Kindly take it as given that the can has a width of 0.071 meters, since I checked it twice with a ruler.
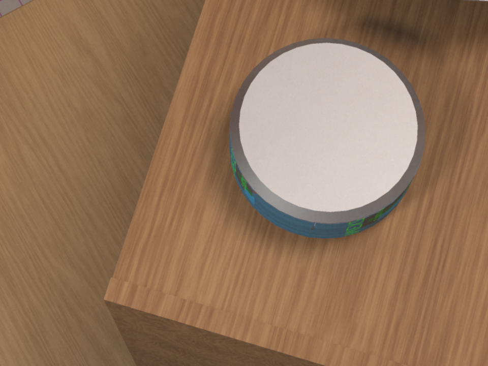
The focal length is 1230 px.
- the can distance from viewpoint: 0.445 meters
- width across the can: 0.071 meters
